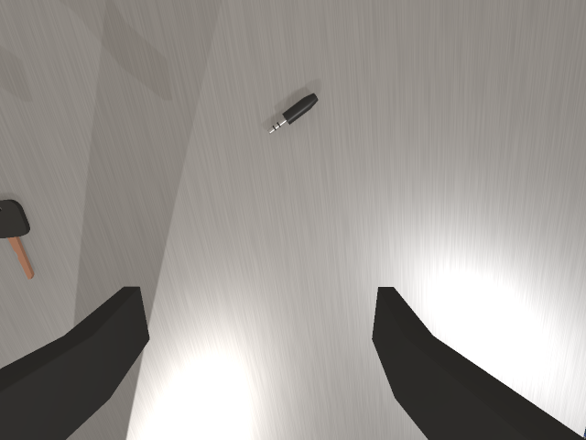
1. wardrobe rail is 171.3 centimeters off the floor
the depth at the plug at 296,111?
~17.4 centimeters
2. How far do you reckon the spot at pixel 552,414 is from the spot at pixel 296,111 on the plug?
~37.3 centimeters
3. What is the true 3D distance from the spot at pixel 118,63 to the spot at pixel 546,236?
~32.7 centimeters
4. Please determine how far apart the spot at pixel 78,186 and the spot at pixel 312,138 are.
~16.6 centimeters
